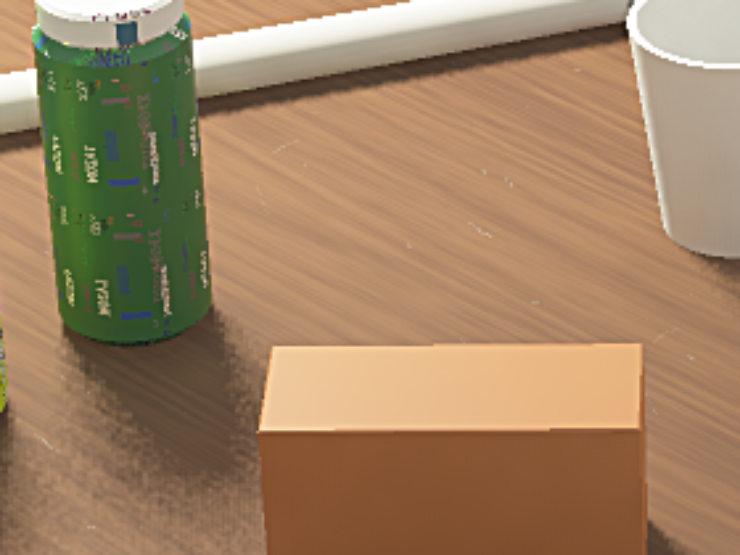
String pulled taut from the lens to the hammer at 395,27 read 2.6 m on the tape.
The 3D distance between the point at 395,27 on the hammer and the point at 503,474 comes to 0.52 m.
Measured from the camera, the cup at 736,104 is 2.36 m away.
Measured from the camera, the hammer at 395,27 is 2.6 m away.
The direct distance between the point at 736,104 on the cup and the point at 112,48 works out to 0.31 m.
